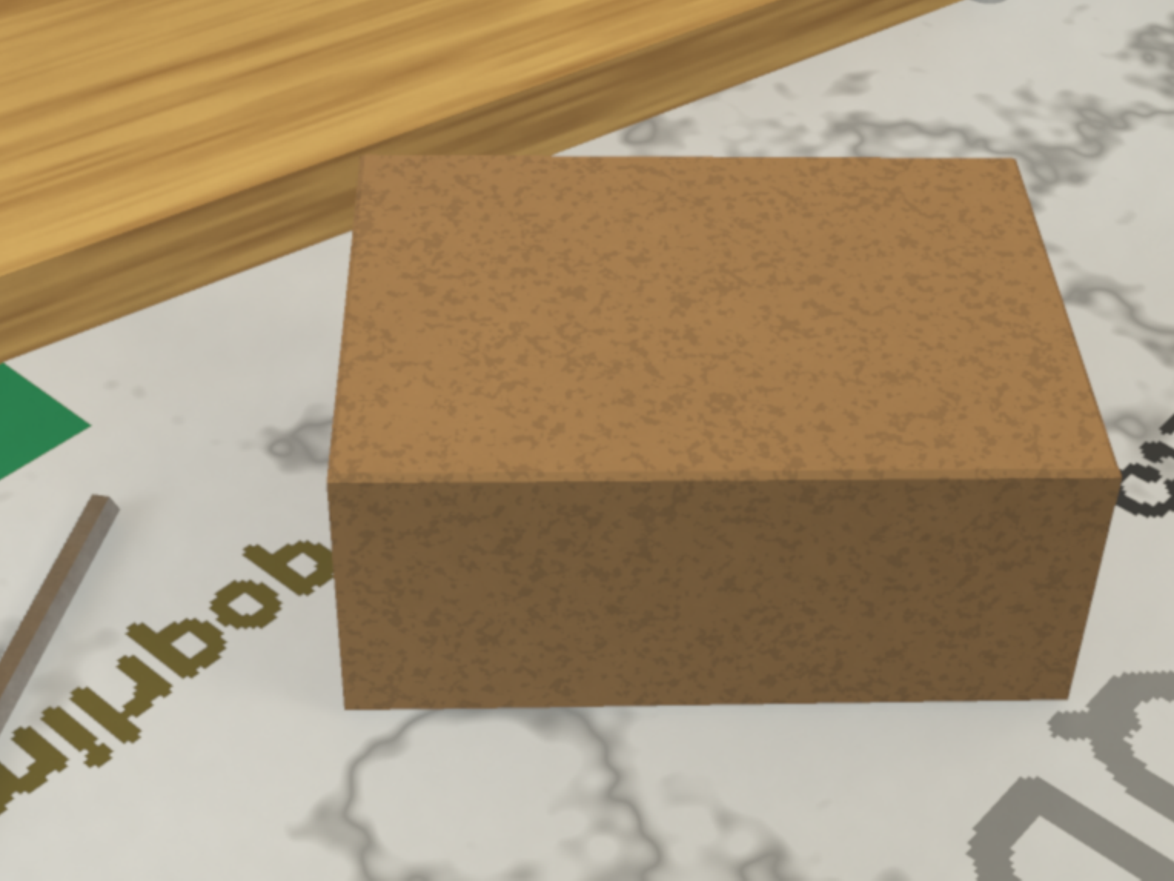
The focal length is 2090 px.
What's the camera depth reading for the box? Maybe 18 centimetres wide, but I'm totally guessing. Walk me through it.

True size ~ 9.5 cm
Endpoints: (332, 432), (1107, 432)
Size in pixels = 1107 - 332 = 775 px
Depth = focal length * true size / size in pixels = 2090 * 9.5 / 775 = 25.6 cm
